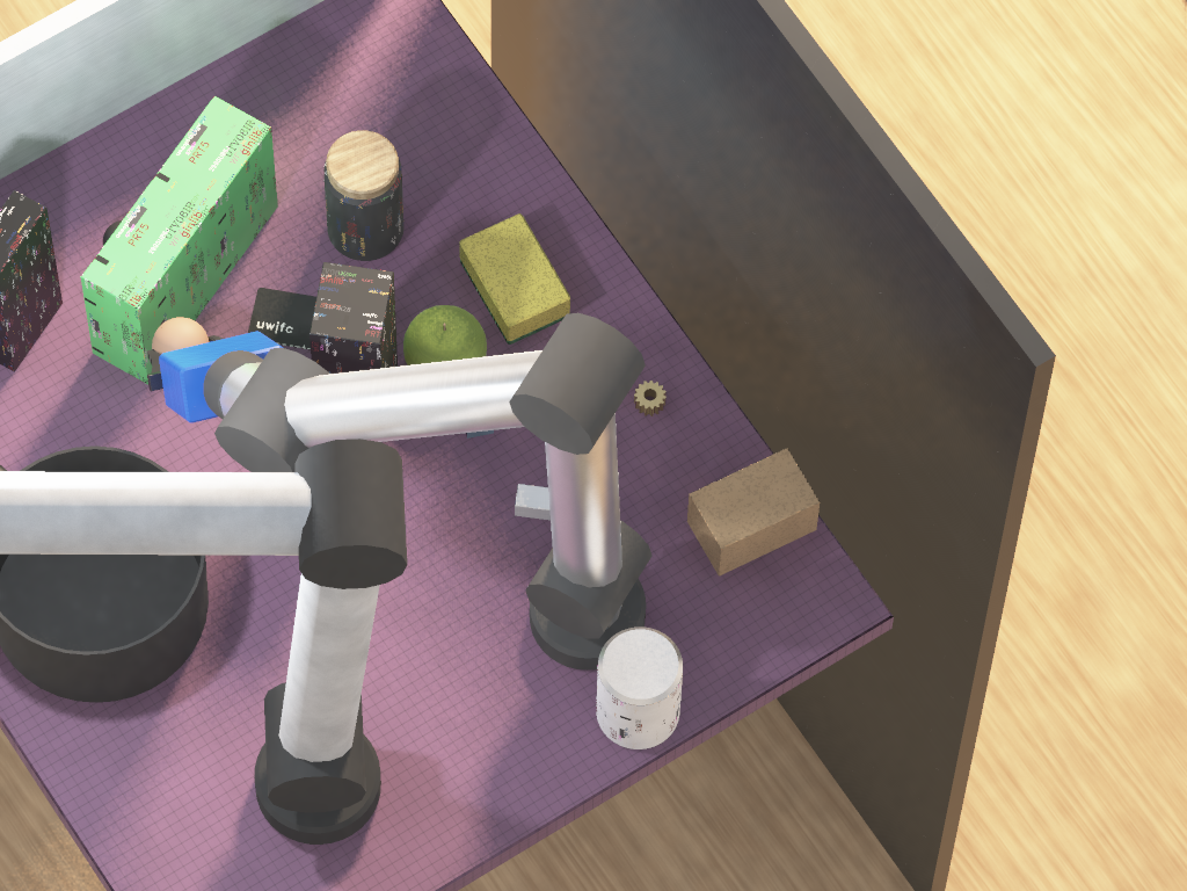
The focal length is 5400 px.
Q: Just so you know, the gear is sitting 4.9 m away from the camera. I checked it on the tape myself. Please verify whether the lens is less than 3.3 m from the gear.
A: nope
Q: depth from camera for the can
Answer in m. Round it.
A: approximately 4.7 m
